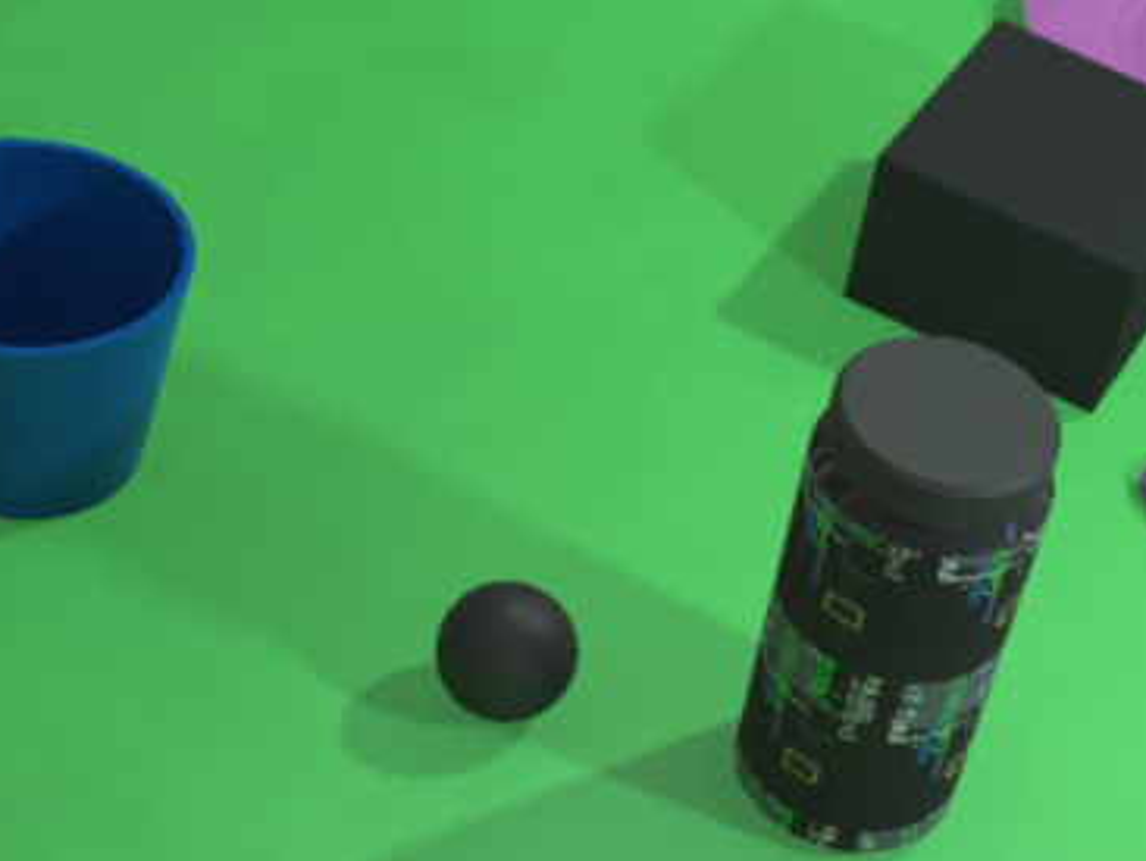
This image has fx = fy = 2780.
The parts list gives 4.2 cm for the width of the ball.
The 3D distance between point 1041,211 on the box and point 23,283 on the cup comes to 34.5 cm.
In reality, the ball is 4.2 cm wide.
